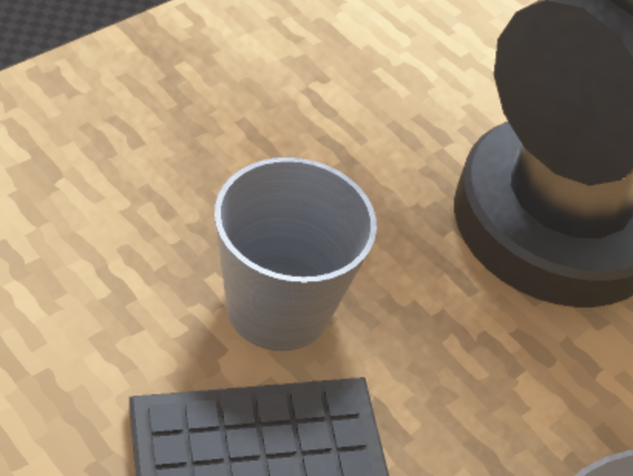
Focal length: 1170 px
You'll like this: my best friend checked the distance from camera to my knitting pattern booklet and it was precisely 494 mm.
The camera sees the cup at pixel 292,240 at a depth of 689 mm.
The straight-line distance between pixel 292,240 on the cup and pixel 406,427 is 128 mm.
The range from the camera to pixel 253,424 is 618 mm.
